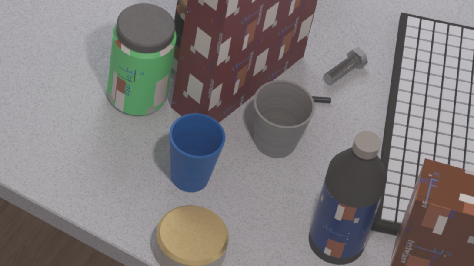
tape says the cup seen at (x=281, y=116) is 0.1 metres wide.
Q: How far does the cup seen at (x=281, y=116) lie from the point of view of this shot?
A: About 2.81 metres.
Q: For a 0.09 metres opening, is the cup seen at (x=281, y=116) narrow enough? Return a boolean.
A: False
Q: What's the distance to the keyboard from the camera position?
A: About 2.87 metres.
